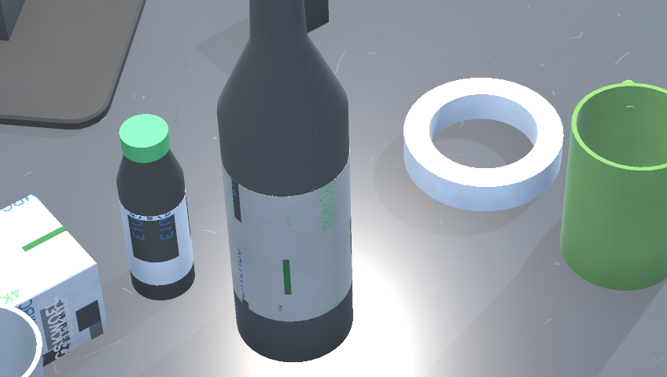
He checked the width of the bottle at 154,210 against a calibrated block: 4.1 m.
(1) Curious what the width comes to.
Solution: Roughly 4.1 centimetres. The 4.1 m figure must have the wrong number or unit.
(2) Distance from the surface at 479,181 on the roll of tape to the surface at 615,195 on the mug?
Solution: 12.5 centimetres.
